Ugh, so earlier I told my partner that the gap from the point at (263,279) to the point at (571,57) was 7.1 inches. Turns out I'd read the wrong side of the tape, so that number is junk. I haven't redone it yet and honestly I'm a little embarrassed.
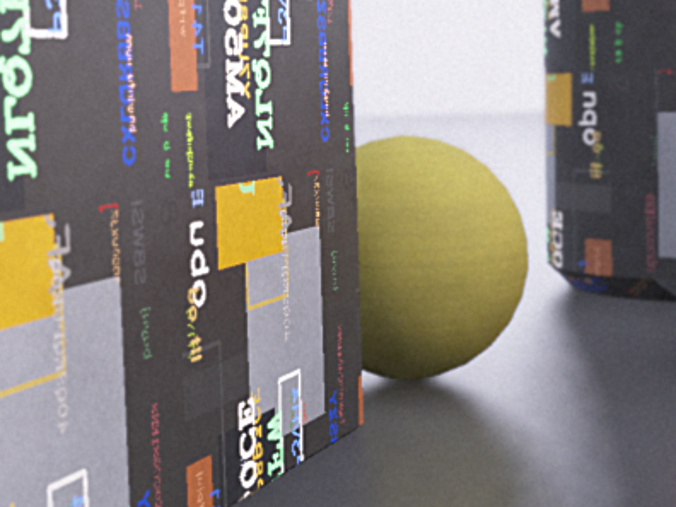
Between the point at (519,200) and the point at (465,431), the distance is 17.9 inches.
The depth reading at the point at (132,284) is 6.8 inches.
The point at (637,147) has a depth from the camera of 14.2 inches.
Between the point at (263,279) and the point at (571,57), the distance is 7.4 inches.
